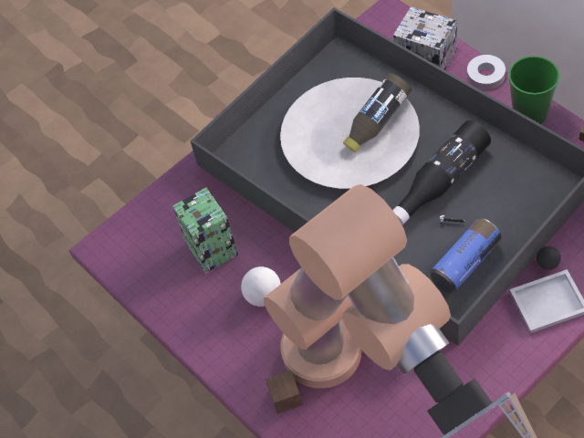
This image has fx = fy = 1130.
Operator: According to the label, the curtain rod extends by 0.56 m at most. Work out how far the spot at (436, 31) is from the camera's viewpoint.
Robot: Maybe 2.09 m.
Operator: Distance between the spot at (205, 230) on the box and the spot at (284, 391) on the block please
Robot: About 0.3 m, straight-line.
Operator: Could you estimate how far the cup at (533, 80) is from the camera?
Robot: Around 2.04 m.
